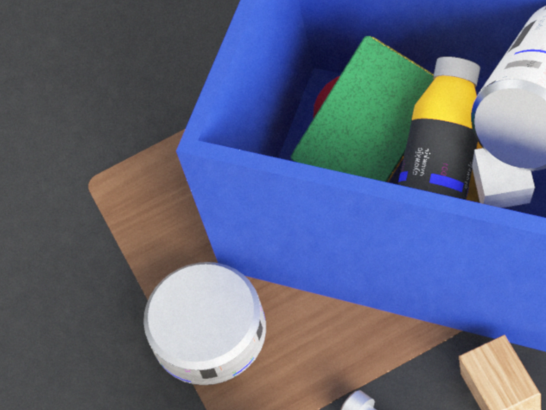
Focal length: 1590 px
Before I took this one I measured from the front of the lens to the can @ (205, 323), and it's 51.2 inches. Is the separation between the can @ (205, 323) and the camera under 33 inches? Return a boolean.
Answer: false
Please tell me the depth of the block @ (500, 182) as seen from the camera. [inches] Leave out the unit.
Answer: 47.3
